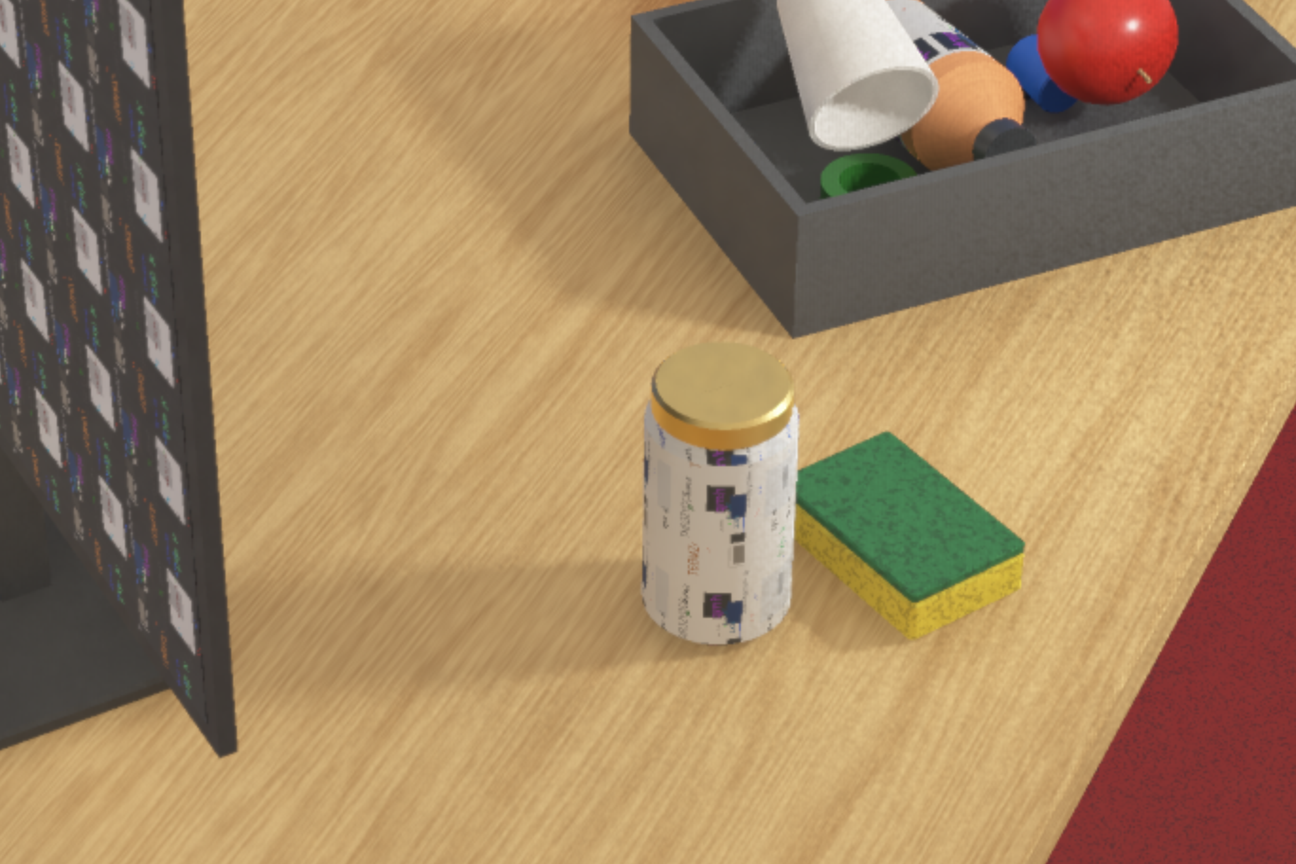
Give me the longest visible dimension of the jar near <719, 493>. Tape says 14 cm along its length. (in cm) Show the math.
Real size = 14.0 cm, as given
No estimate is needed, so the answer is 14.0 cm.
